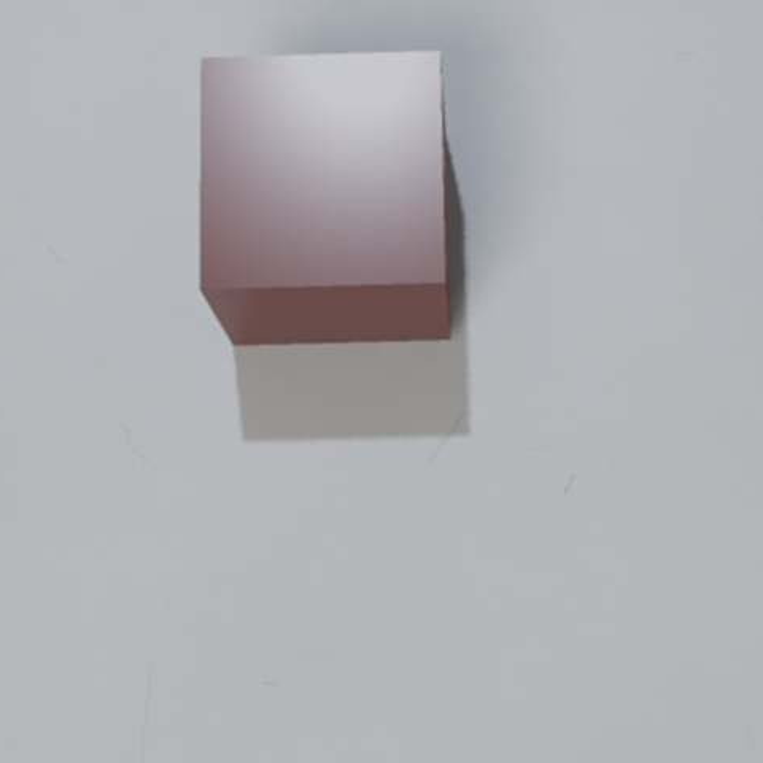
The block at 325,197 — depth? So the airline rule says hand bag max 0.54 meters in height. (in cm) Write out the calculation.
Actual size ≈ 3.6 cm
Edges: (200, 202), (446, 195)
Apparent size = sqrt((446 - 200)^2 + (202 - 195)^2) = 246 px
Focal length ≈ 1870 px
Depth = focal length * actual size / apparent size = 1870 * 3.6 / 246 = 27.4 cm
